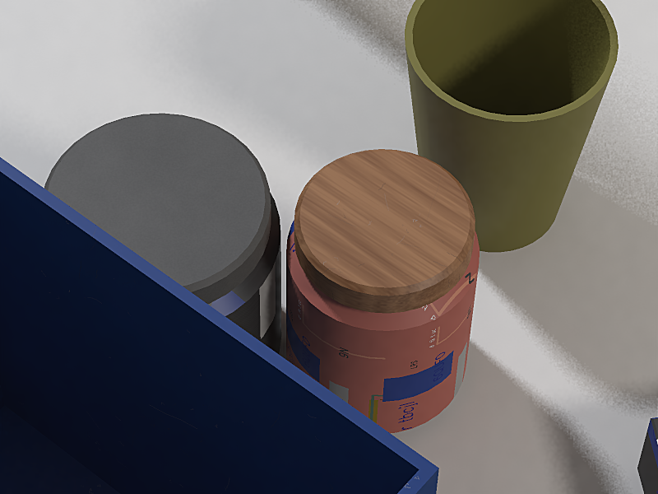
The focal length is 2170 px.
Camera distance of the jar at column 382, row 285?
Somewhere near 0.753 m.
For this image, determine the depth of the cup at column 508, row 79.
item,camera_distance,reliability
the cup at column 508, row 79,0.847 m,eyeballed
That's 0.881 m.
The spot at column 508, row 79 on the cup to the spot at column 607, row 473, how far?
Approximately 0.168 m.
